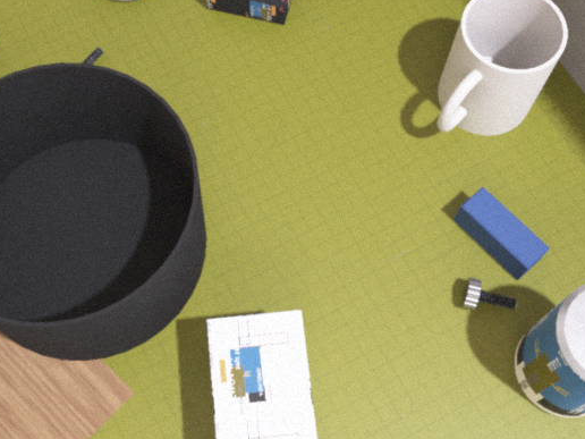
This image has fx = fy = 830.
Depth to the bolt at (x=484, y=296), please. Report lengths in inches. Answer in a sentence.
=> The range from the camera to the bolt at (x=484, y=296) is 25.5 in.
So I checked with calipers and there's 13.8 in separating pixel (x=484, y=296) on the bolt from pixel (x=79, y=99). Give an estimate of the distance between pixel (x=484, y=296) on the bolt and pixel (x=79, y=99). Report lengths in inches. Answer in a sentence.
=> As the crow flies, pixel (x=484, y=296) on the bolt to pixel (x=79, y=99) is 13.8 in.
